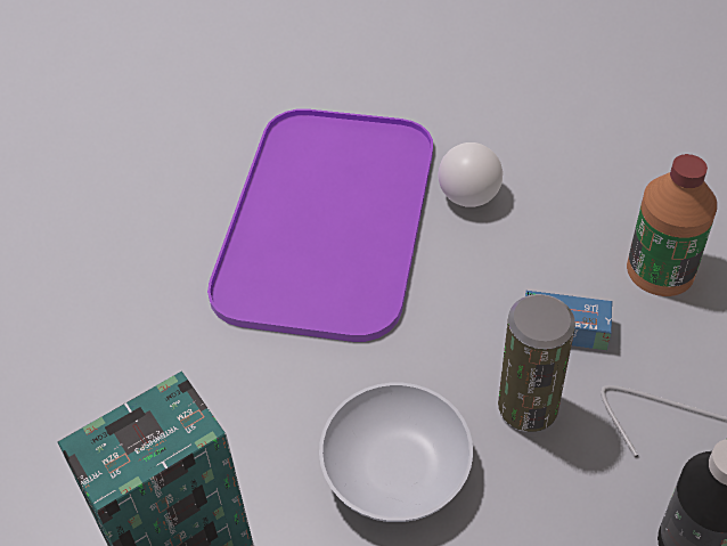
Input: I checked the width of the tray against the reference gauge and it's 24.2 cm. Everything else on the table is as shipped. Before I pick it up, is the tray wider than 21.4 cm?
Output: yep
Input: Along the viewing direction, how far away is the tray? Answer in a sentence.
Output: Seen from the camera, the tray lies at a depth of 133.9 cm.
